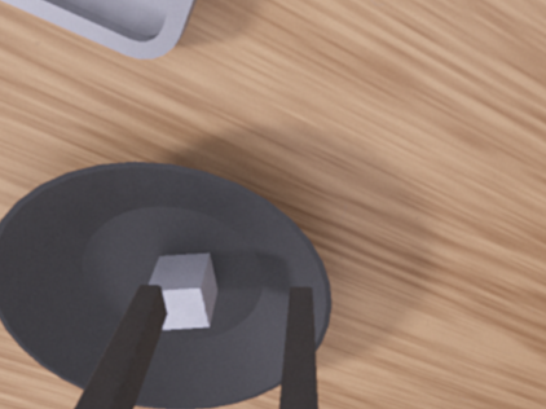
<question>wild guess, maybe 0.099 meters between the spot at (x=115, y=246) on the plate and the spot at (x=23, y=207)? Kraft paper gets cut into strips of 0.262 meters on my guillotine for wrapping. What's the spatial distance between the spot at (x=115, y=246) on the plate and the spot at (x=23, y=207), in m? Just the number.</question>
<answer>0.051</answer>
